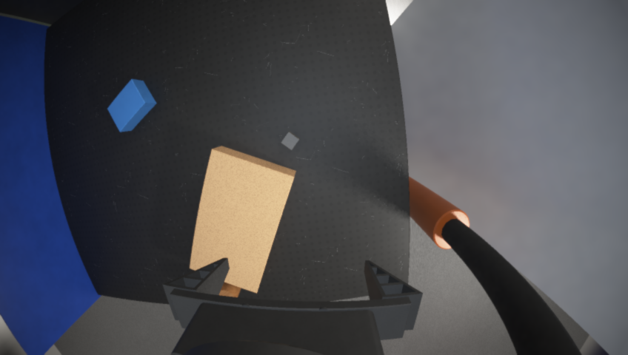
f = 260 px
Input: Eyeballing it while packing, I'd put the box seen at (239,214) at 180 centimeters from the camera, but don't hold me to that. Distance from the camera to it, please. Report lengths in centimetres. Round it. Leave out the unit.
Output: 43
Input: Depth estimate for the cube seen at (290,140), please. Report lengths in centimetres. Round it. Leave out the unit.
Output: 43
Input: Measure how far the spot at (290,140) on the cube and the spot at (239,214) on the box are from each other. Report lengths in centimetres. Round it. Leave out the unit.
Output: 15
